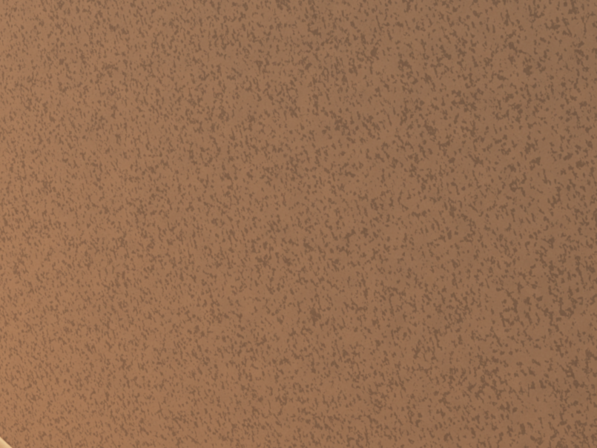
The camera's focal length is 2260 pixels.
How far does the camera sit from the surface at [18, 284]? 417 mm
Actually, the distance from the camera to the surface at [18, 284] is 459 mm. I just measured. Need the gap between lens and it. 459 mm
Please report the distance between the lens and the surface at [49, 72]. 427 mm
